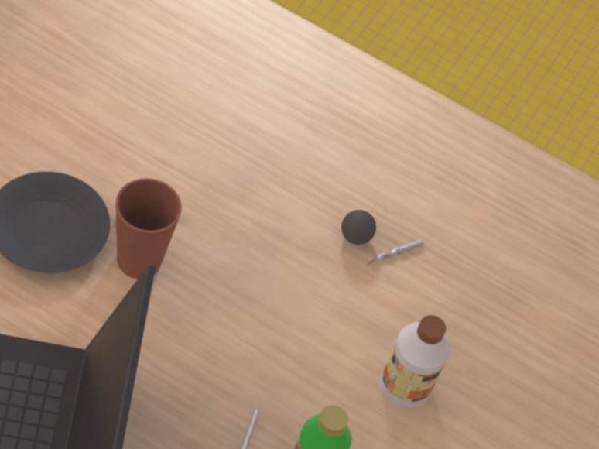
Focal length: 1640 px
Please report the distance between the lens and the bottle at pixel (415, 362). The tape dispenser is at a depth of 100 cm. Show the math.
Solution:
Physical span ≈ 5.9 cm
Endpoints: (392, 348), (440, 372)
Span in pixels = sqrt((440 - 392)^2 + (372 - 348)^2) = 54 px
Distance from the camera = focal length * physical span / span in pixels = 1640 * 5.9 / 54 = 179.2 cm
